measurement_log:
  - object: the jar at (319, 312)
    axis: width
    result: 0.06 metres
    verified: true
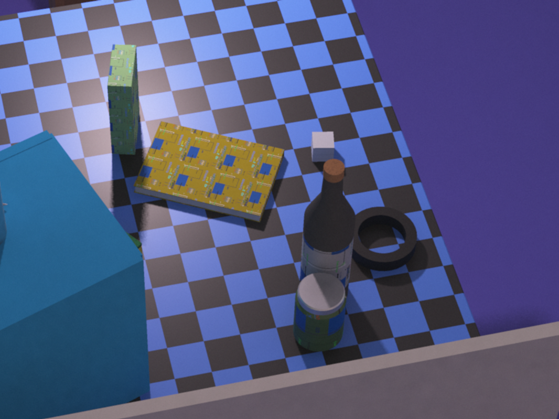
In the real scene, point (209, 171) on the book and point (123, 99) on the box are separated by 0.15 metres, point to point.
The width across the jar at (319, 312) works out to 0.06 metres.
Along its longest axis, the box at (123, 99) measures 0.15 metres.
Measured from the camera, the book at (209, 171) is 2.3 metres away.
